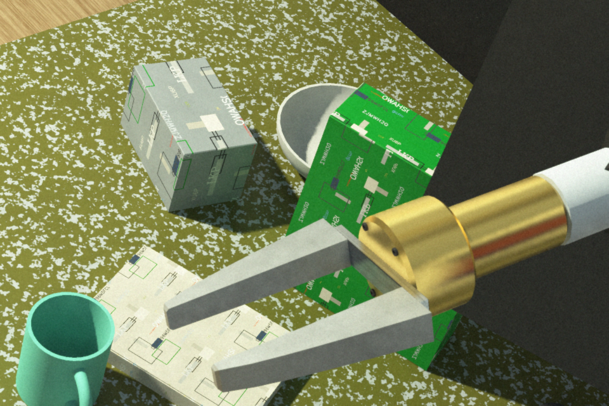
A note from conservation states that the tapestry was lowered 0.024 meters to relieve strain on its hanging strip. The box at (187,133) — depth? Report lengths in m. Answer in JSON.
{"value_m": 1.298}

